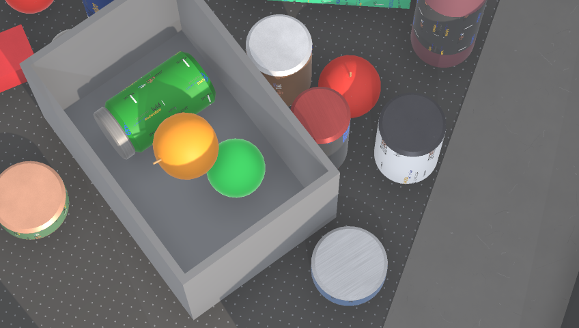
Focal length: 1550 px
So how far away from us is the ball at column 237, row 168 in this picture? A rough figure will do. About 6 feet.
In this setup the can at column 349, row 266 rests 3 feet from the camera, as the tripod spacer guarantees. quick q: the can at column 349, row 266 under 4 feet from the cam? Yes.
